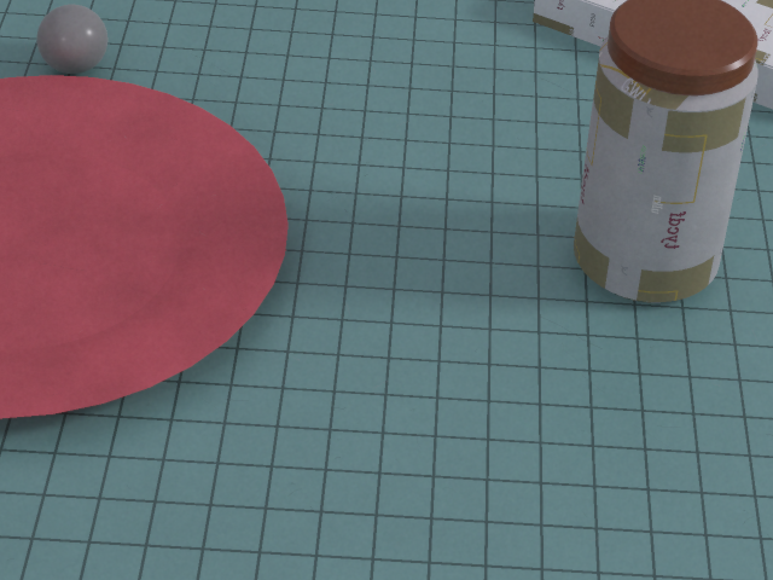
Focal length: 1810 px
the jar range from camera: 0.855m.
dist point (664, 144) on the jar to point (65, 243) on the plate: 0.31m.
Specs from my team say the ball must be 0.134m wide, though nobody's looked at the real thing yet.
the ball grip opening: 0.039m.
